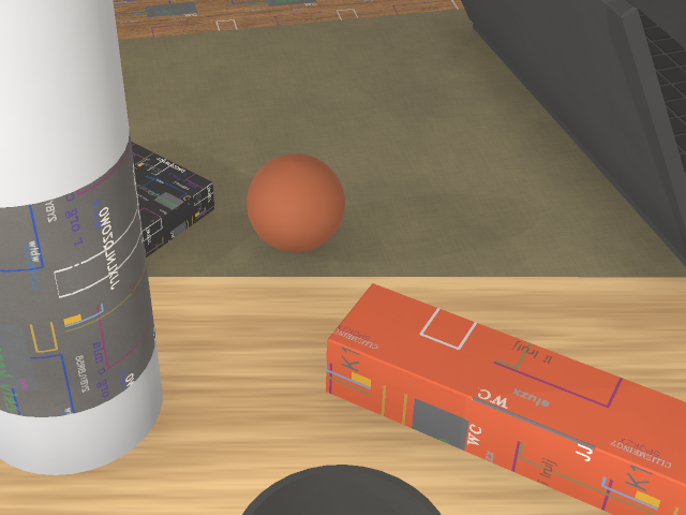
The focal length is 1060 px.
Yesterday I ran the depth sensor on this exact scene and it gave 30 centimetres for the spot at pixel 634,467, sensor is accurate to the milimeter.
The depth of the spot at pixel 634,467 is 30 centimetres.
